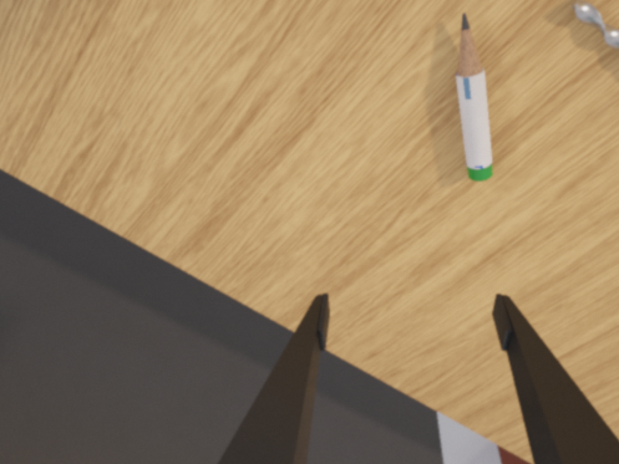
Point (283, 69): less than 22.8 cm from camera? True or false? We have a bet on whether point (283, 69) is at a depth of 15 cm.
false
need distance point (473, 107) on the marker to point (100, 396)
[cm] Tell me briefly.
Just about 51.1 cm.
